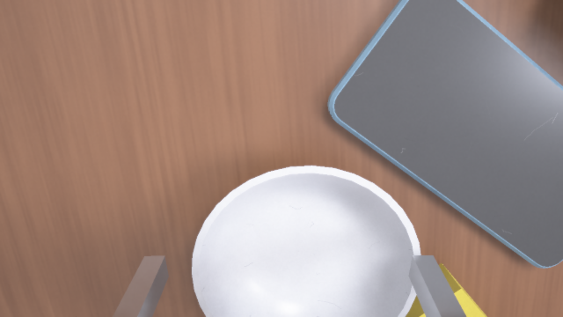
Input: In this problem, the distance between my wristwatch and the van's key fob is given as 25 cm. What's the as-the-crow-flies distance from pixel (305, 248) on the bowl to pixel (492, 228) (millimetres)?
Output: Approximately 90 mm.
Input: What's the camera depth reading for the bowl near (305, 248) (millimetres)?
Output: It's 180 mm away.
